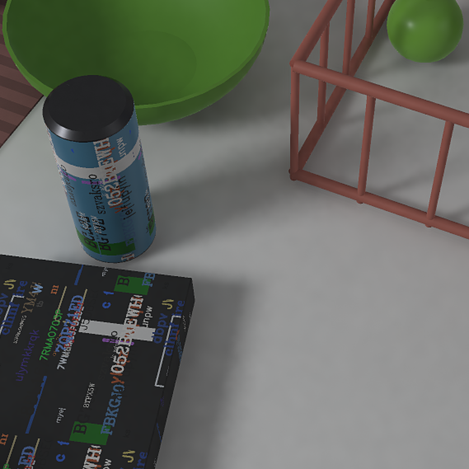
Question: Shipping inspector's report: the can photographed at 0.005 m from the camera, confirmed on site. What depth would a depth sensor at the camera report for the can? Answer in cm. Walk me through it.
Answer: 0.005 m can't be right, so I'll go by the picture.
Actual size ≈ 5.1 cm
Edges: (62, 180), (142, 157)
Apparent size = √((142 - 62)² + (180 - 157)²) = 83 px
Focal length ≈ 970 px
Distance = focal length × actual size / apparent size = 970 × 5.1 / 83 = 59.6 cm
